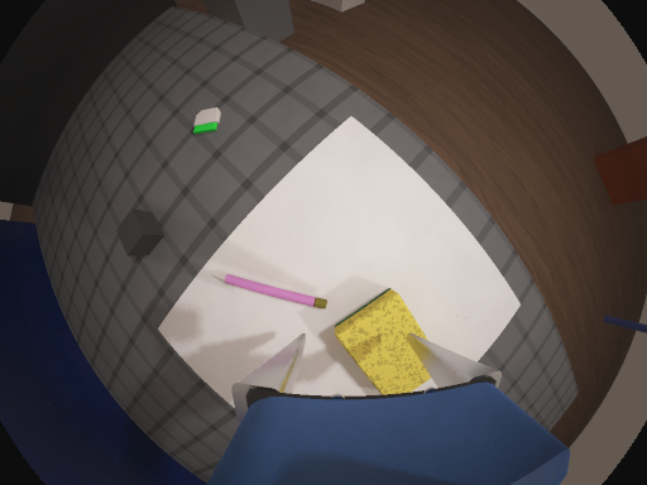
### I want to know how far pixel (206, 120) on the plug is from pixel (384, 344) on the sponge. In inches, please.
11.5

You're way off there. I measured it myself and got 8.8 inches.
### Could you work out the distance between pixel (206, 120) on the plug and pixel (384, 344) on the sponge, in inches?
8.8

